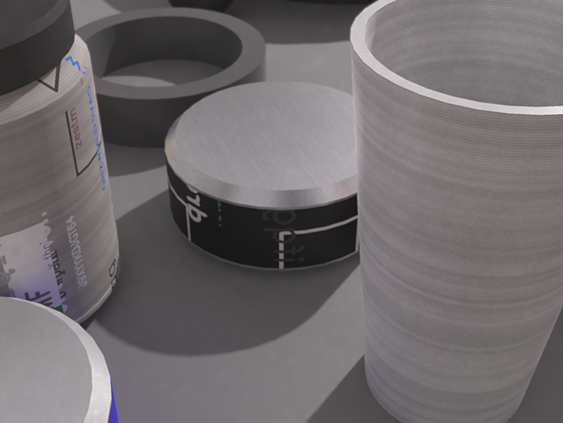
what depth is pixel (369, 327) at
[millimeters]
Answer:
223mm
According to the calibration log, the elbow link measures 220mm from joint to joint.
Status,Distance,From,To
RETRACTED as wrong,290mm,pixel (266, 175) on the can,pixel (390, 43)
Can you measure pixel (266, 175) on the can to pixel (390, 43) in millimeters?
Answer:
80mm
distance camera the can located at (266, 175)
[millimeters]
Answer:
269mm
